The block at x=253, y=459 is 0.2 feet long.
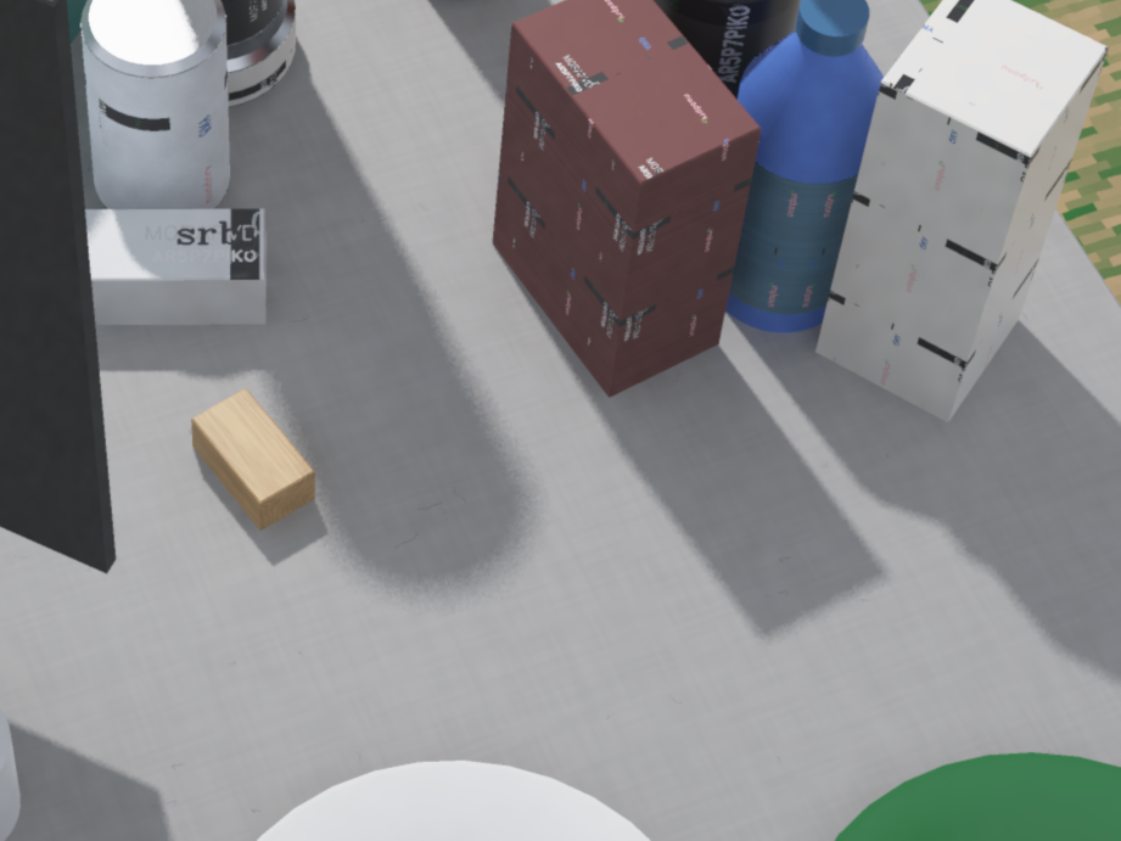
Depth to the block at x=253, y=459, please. about 4.6 feet
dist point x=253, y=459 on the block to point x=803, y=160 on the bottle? about 0.9 feet
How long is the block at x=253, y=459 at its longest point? 0.2 feet
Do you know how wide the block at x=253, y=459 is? about 0.1 feet
